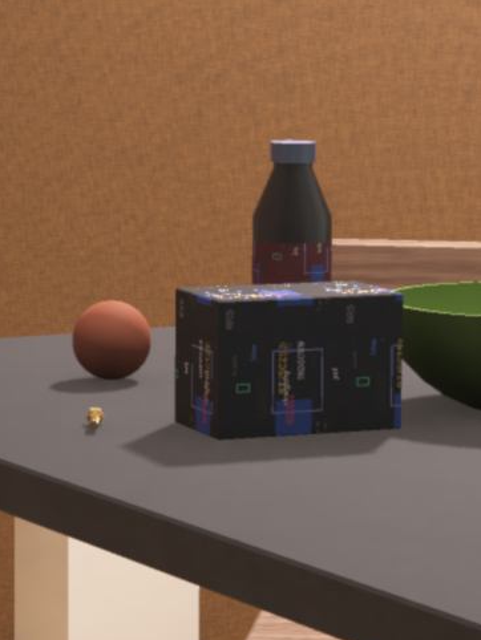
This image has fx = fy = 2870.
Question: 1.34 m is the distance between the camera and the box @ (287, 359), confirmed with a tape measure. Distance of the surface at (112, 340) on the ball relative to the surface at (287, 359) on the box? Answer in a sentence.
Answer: It comes to 0.18 m.

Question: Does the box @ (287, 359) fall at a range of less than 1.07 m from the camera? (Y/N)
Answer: N

